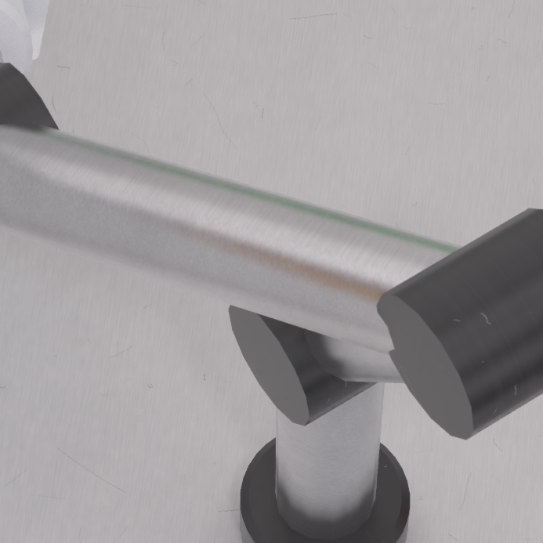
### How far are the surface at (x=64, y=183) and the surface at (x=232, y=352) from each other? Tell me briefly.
Roughly 296mm.

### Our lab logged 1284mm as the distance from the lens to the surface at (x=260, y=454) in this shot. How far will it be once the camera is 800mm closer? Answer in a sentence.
That comes to 484mm.

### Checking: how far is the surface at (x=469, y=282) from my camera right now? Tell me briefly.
972mm from the camera.

